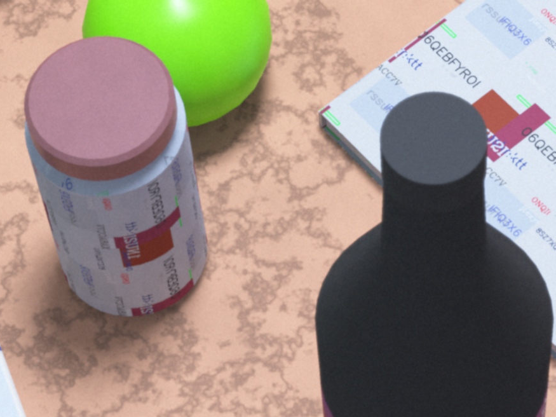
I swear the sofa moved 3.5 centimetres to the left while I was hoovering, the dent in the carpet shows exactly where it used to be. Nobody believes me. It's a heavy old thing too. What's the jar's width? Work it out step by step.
Distance from the camera: about 93.3 cm
Edges: (40, 189), (193, 162)
Size in the image = sqrt((193 - 40)^2 + (189 - 162)^2) = 155 px
Focal length: about 2460 px
Actual size = distance from the camera * size in the image / focal length = 93.3 * 155 / 2460 = 5.9 cm
